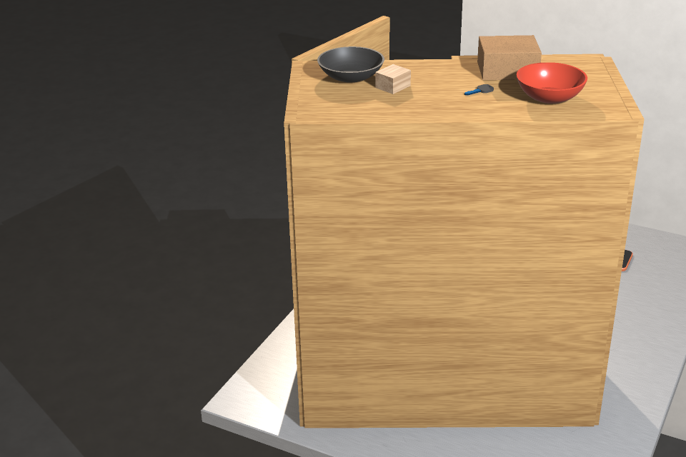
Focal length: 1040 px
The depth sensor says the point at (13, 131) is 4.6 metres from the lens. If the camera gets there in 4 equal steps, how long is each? It works out to 1.15 metres.
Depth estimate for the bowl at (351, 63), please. The depth is 1.62 metres.
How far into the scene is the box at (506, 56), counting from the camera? Depth: 1.55 metres.
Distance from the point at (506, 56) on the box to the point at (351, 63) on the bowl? Straight line: 0.24 metres.
